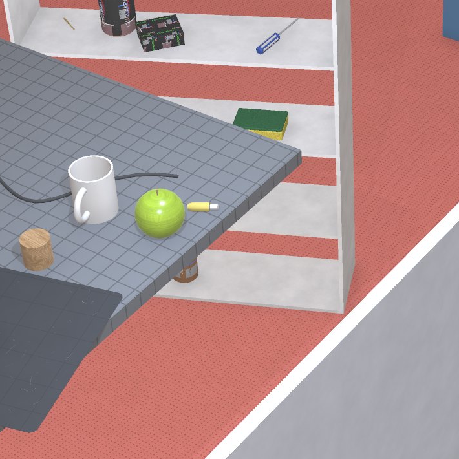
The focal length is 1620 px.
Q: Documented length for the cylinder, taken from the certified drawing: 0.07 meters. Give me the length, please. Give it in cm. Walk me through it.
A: Physical size = 7.0 cm (from the question)
No estimate is needed, so the answer is 7.0 cm.
